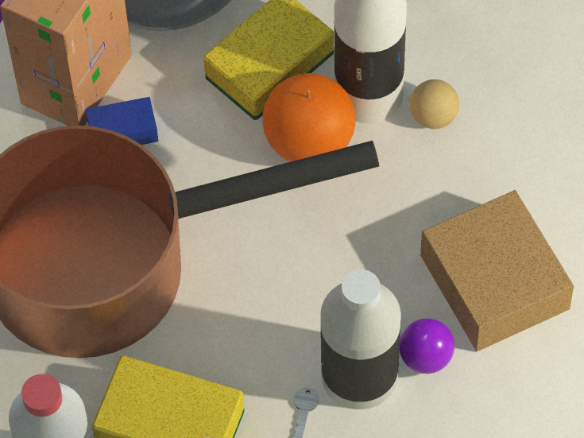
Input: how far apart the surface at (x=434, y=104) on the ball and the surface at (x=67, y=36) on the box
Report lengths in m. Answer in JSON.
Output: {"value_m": 0.32}
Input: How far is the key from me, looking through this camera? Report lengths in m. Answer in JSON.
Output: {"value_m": 2.13}
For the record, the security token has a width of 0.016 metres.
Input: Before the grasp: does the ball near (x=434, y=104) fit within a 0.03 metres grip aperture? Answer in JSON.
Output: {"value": false}
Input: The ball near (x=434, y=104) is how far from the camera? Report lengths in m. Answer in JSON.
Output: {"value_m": 2.22}
